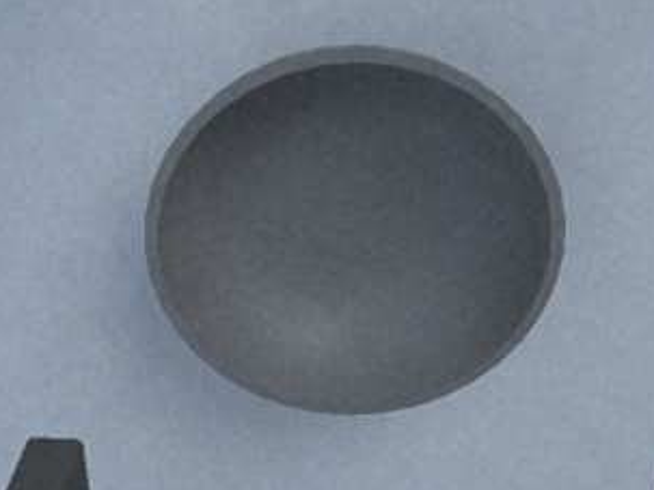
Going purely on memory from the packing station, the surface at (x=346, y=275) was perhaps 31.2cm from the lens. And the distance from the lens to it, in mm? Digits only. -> 227
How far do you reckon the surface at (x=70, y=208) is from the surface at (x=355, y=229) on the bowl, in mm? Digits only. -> 73
